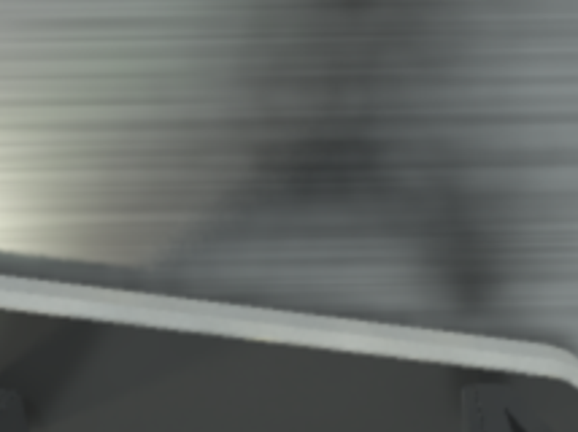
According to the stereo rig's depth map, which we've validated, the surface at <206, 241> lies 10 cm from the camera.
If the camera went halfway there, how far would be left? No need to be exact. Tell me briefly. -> That would be 5 cm.
